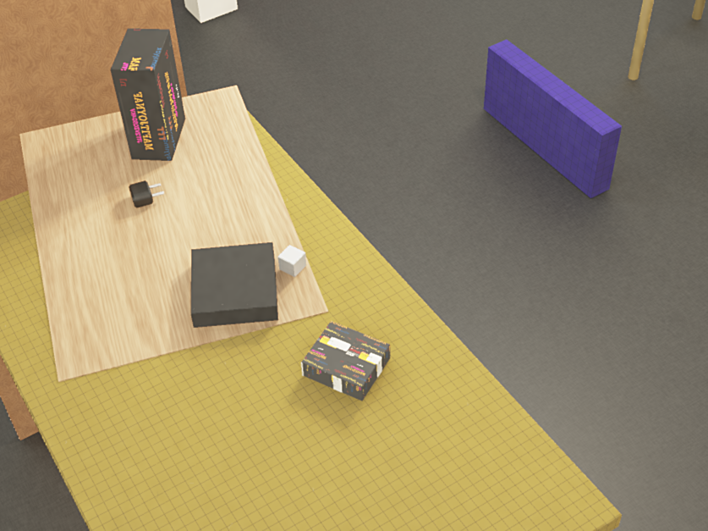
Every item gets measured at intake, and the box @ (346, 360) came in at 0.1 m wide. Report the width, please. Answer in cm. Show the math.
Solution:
Real size = 10.0 cm (given)
So the width is 10.0 cm.
